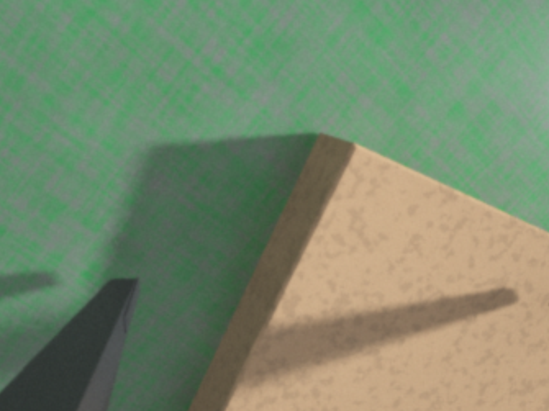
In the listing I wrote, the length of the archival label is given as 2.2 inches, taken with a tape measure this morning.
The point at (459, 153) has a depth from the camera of 5.3 inches.
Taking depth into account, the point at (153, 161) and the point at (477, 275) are 3.5 inches apart.
